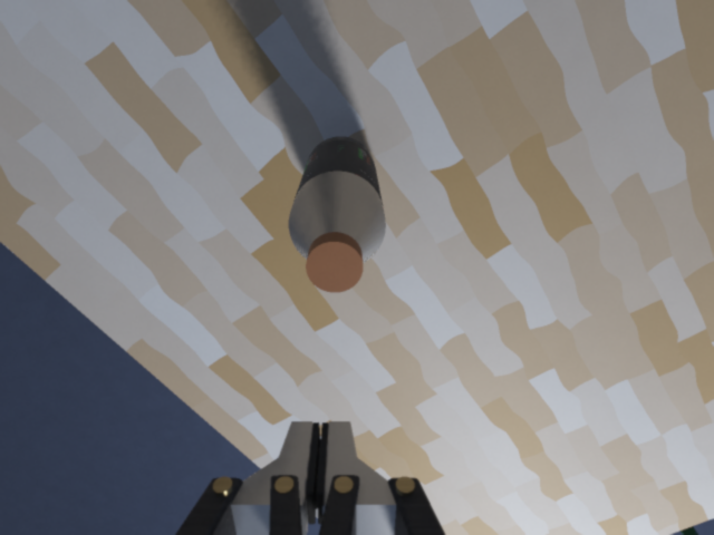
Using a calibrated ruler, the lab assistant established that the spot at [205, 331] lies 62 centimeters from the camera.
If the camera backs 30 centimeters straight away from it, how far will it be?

92 centimeters

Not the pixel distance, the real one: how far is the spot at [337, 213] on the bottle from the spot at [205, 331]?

Around 36.7 centimeters

